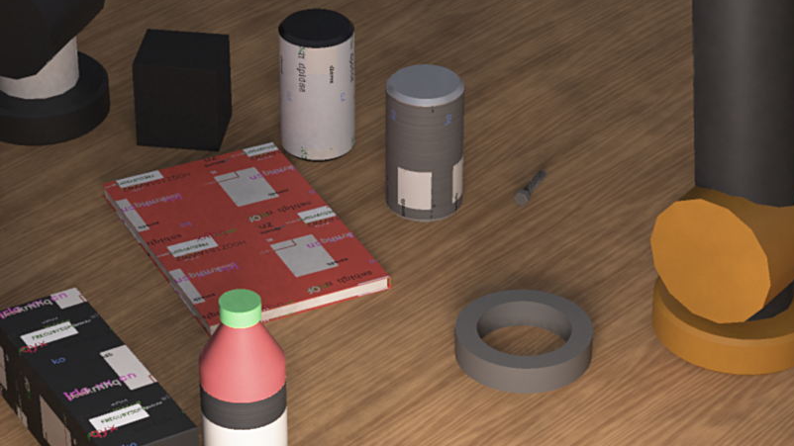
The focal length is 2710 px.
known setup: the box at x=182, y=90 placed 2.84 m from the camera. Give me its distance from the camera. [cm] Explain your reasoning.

Depth ≈ 284.0 cm, as given
So the depth is 284.0 cm.
